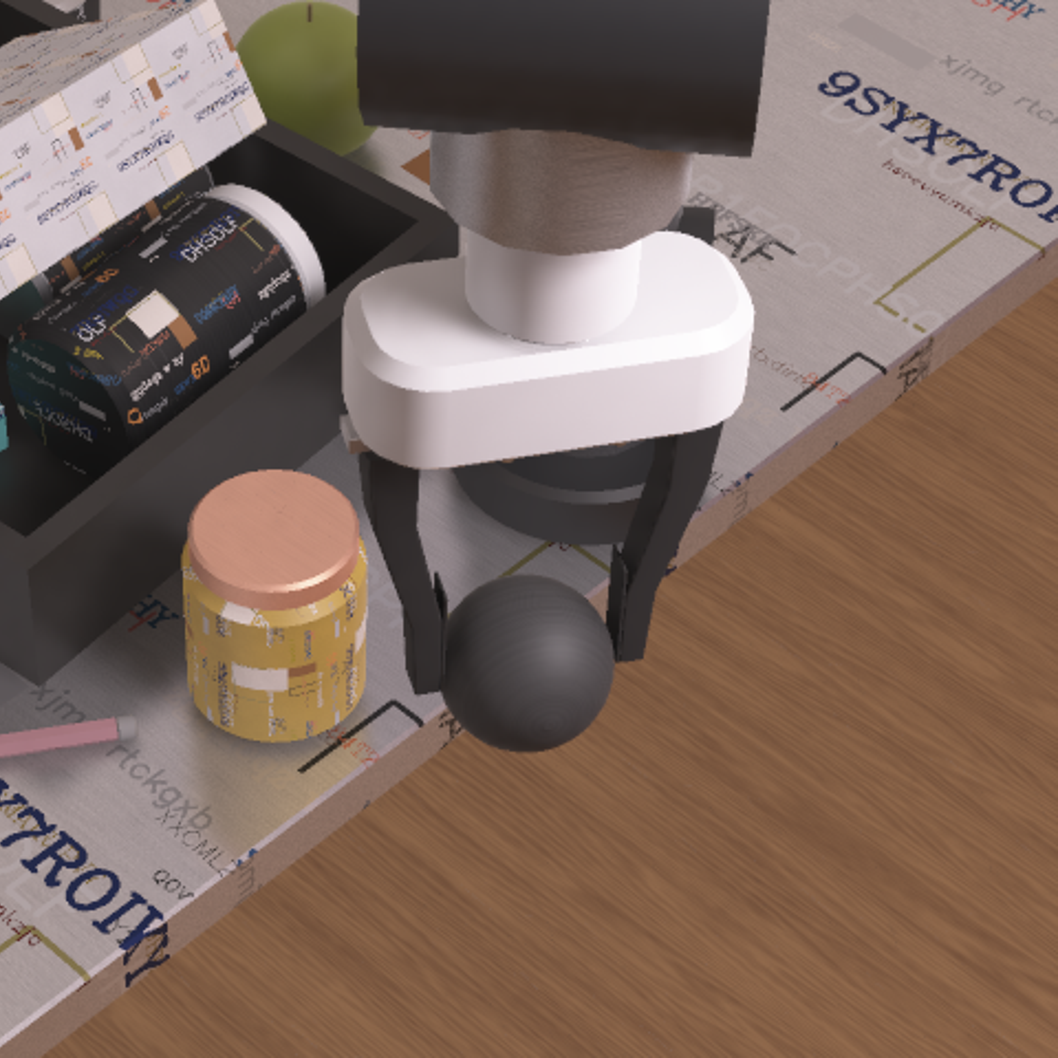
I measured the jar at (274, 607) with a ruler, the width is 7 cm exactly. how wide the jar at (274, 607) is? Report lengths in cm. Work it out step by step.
Physical size ≈ 7.0 cm (as stated)
Answer: 7.0 cm
